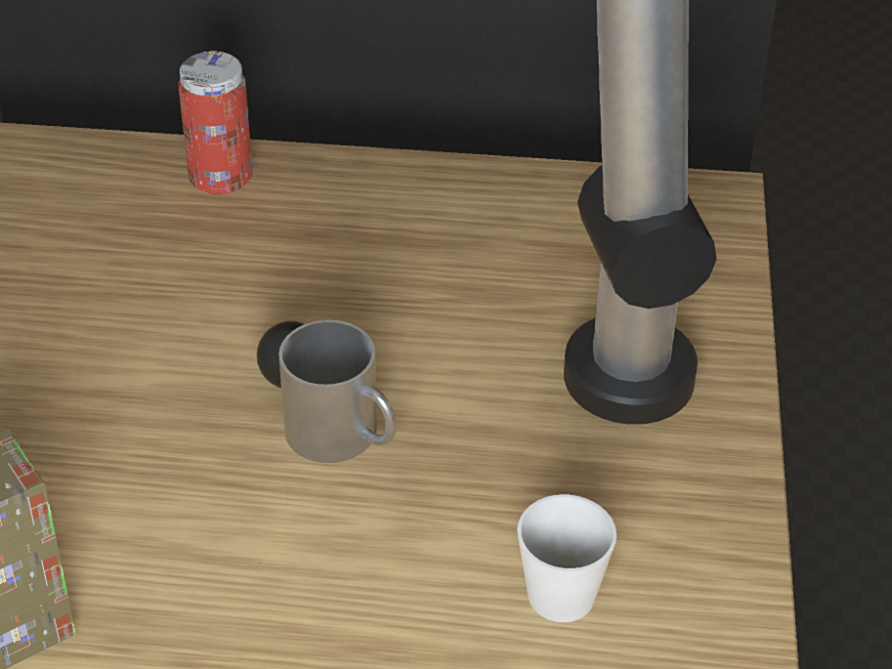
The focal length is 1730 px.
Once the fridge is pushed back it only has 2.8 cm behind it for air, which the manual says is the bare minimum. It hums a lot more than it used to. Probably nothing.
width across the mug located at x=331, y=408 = 9 cm
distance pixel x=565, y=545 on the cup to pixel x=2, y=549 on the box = 48 cm
